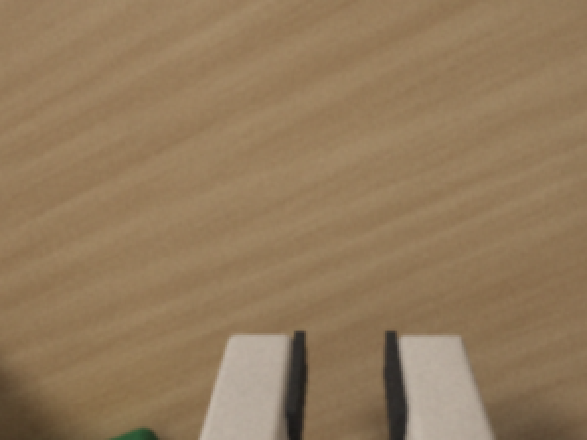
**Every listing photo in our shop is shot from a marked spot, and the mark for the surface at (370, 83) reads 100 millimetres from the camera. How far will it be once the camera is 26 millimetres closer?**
74 millimetres.

